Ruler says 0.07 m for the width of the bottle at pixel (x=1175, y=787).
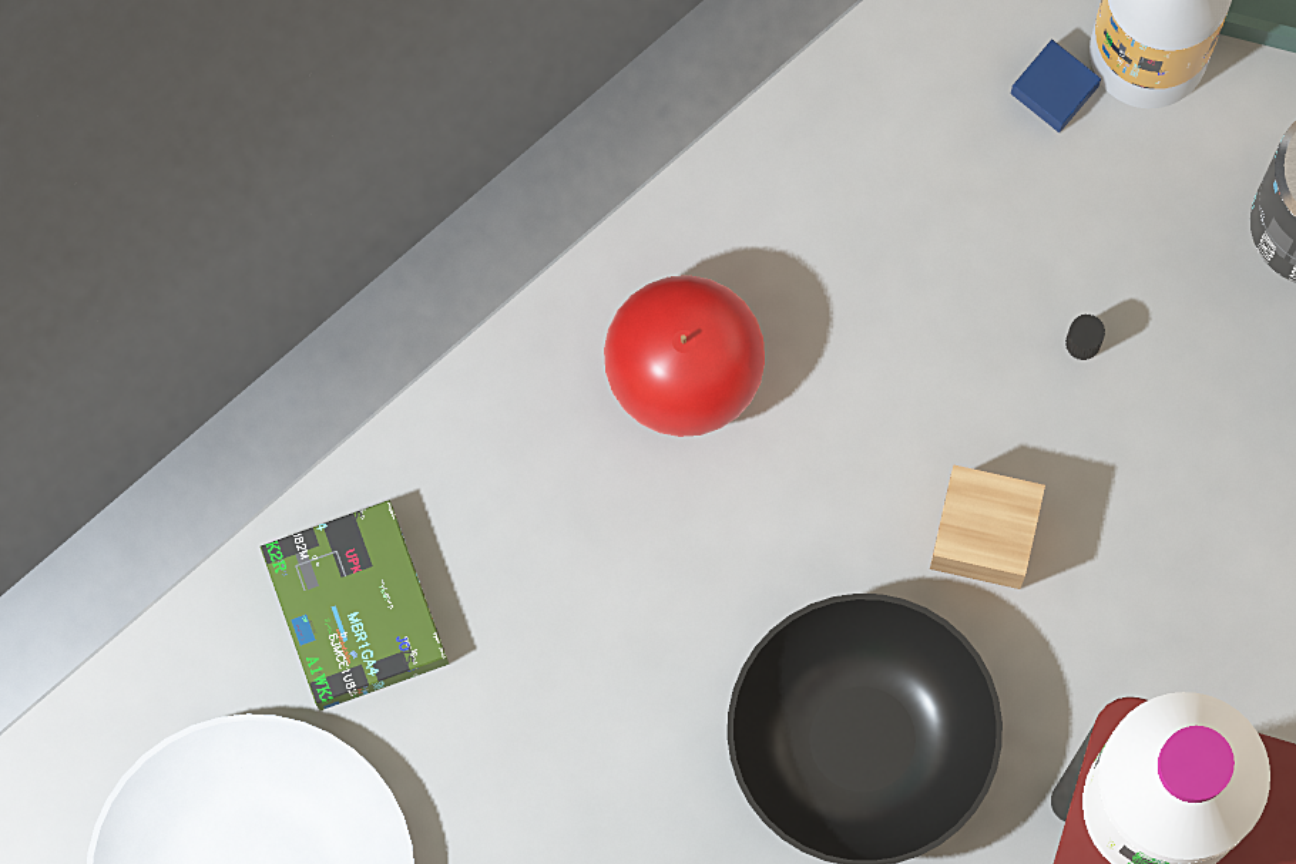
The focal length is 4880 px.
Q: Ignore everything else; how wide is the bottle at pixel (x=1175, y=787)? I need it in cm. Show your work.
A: Actual span ≈ 7.0 cm (your figure)
So the width is 7.0 cm.
